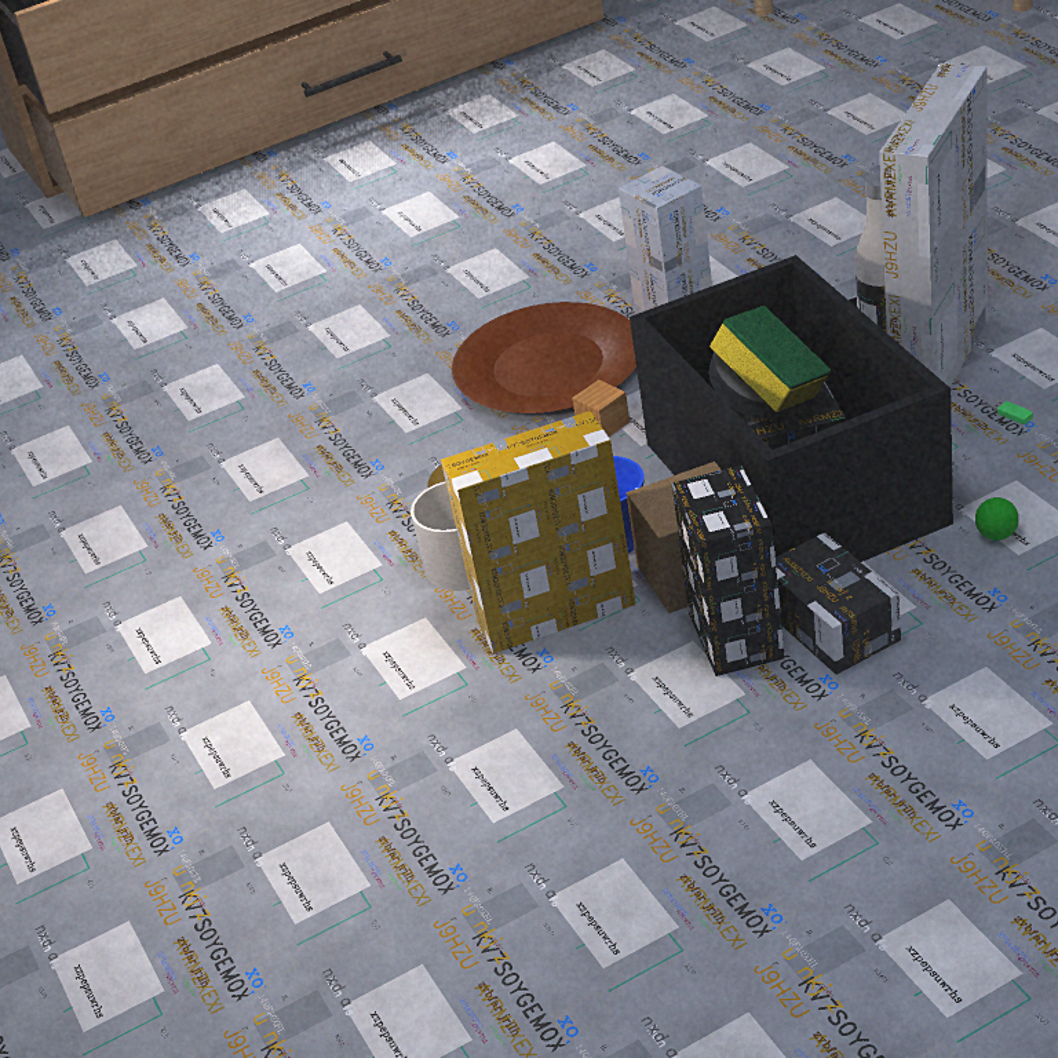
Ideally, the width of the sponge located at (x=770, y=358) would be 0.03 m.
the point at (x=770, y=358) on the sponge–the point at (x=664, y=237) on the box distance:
0.29 m
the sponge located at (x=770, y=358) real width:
0.07 m
